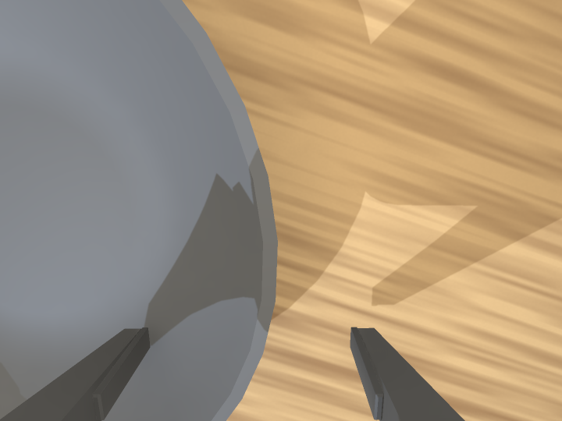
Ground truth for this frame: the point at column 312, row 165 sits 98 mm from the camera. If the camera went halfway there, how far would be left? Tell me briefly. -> It works out to 49 mm.
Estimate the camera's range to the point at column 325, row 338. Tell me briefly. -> It's 113 mm away.
